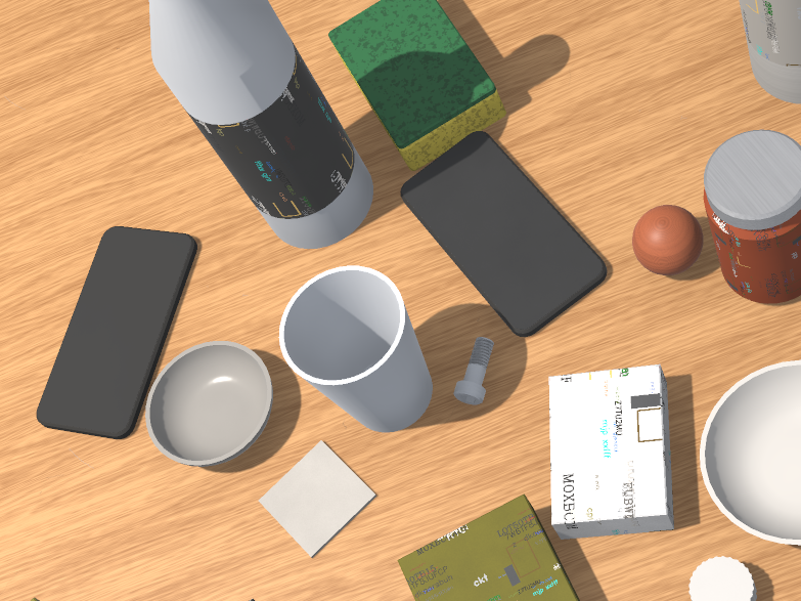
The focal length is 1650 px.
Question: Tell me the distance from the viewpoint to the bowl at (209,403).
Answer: Approximately 1.067 metres.

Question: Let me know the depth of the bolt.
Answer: Approximately 1.008 metres.

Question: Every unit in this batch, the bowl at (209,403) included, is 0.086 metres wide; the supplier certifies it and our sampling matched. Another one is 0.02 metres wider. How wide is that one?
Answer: 0.106 metres.

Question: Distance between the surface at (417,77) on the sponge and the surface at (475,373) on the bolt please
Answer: Approximately 0.216 metres.

